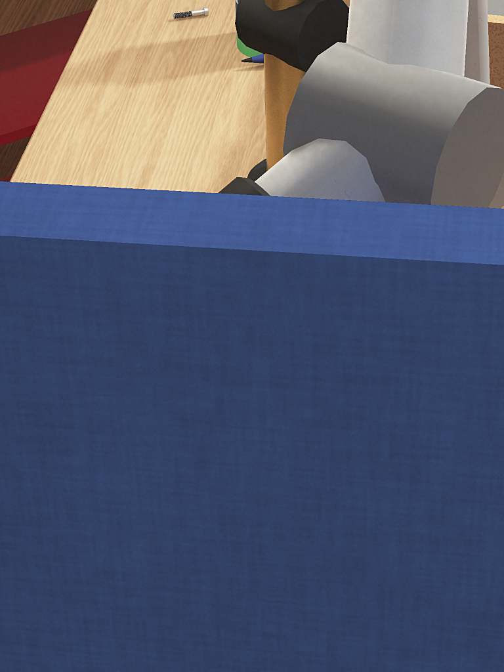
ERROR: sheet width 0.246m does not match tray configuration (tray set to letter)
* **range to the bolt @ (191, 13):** 1.464m
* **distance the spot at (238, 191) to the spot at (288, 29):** 0.315m
